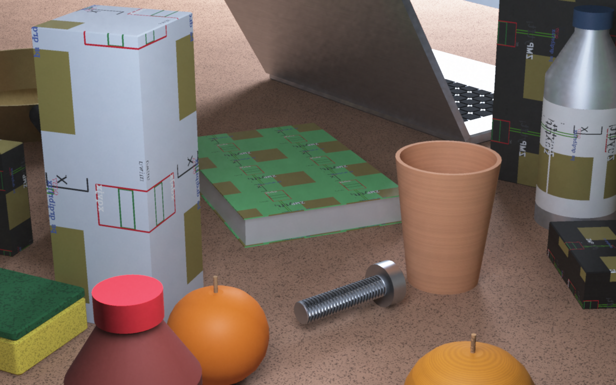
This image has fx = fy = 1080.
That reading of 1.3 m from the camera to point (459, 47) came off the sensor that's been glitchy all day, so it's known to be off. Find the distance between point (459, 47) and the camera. 1.447 m
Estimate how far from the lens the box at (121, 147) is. 0.665 m
